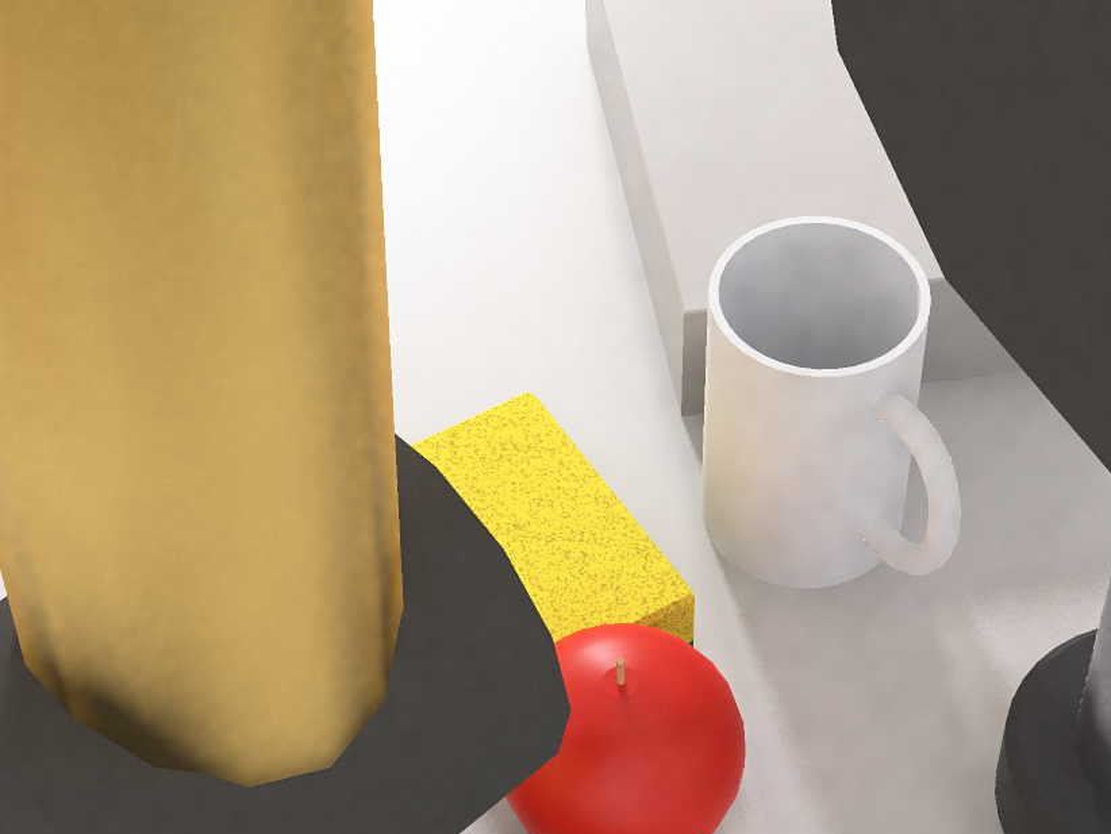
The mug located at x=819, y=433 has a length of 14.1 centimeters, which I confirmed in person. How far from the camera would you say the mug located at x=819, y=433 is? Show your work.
Actual span = 14.1 cm, as given
Endpoints: (796, 218), (840, 583)
Span in the image = √((840 − 796)² + (583 − 218)²) = 368 px
Focal length ≈ 2560 px
Depth = focal length × actual span ÷ span in the image = 2560 × 14.1 ÷ 368 = 98.1 cm
